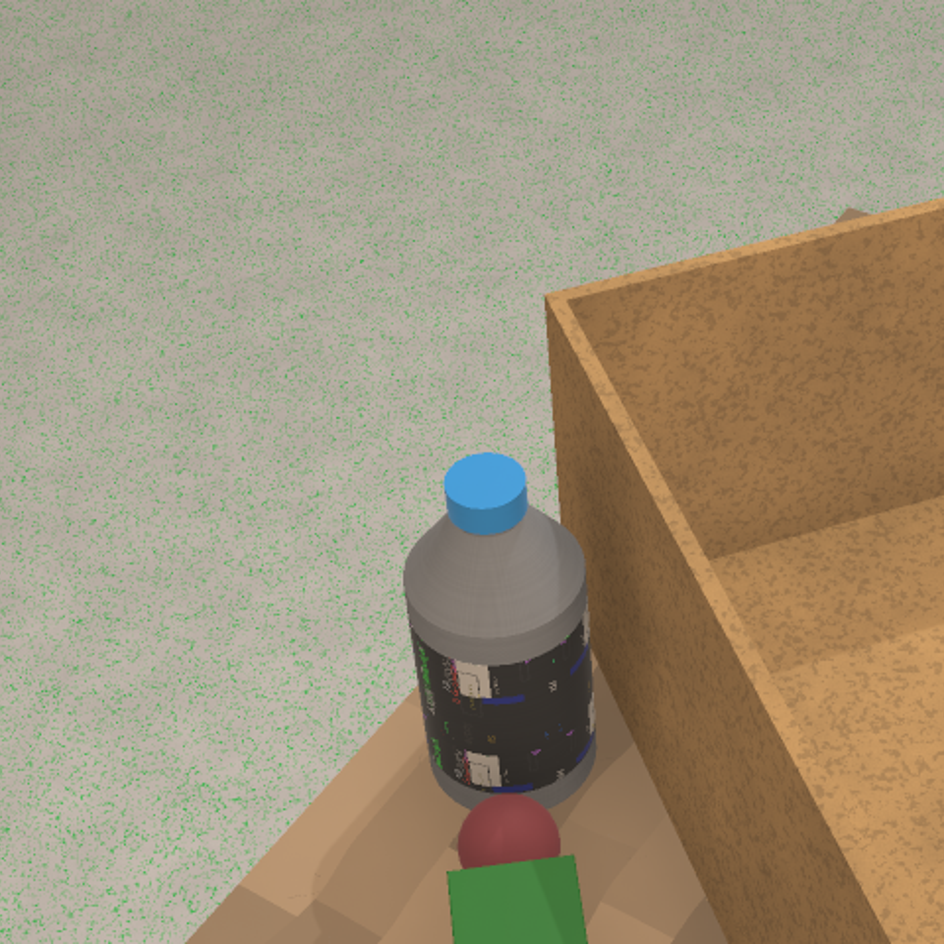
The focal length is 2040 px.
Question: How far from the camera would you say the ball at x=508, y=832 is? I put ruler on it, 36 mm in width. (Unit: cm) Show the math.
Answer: True size: about 3.6 cm (from the question)
Edge pixels: (459, 834), (553, 821)
Size in pixels = sqrt((553 - 459)^2 + (834 - 821)^2) = 95 px
Distance from the camera = focal length * true size / size in pixels = 2040 * 3.6 / 95 = 77.3 cm
